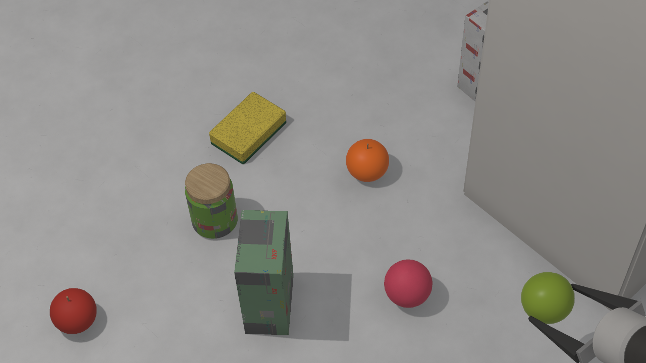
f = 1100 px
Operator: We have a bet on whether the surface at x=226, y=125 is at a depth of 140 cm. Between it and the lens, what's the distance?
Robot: 170 cm
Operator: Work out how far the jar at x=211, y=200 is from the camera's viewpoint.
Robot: 153 cm
